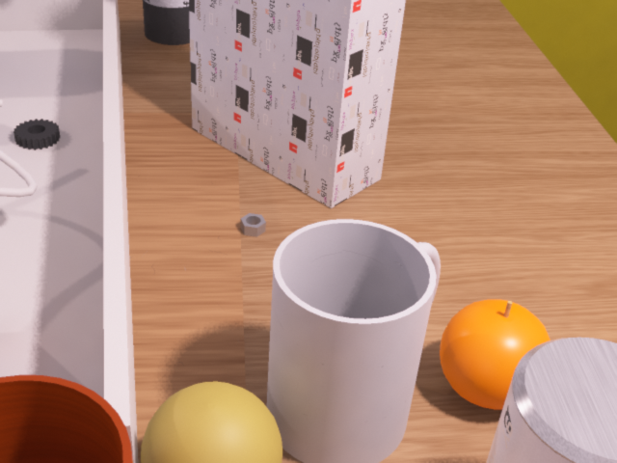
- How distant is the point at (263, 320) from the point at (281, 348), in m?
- Straight-line distance, the point at (281, 348) to the point at (263, 320): 0.117m.
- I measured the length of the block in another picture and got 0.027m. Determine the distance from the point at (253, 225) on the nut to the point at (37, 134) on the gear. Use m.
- Going straight from the point at (253, 225) on the nut to the point at (37, 134) on the gear covers 0.206m.
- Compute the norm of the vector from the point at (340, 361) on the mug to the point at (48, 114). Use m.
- The 3D distance between the point at (340, 361) on the mug and the point at (48, 114) comes to 0.429m.
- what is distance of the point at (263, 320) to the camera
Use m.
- The point at (263, 320) sits 0.507m from the camera.
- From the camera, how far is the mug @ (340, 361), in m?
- The depth of the mug @ (340, 361) is 0.372m.
